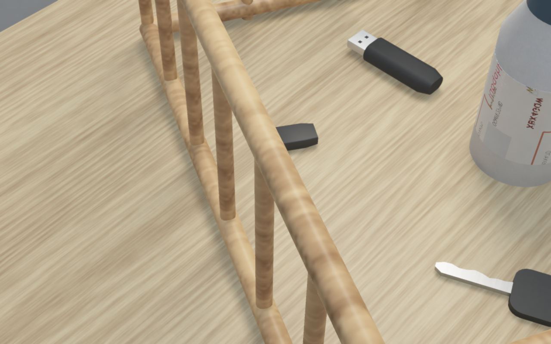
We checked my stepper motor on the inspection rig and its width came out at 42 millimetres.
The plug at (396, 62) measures 15 millimetres across.
